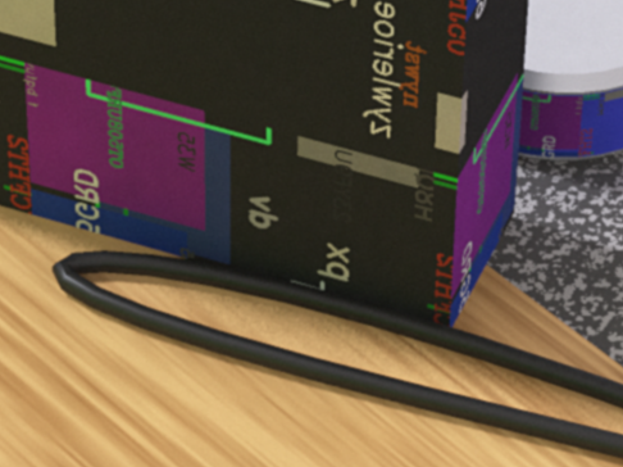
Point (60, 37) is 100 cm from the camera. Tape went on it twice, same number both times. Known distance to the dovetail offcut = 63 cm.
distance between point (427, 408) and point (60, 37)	14.9 cm.
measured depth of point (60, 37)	100 cm.
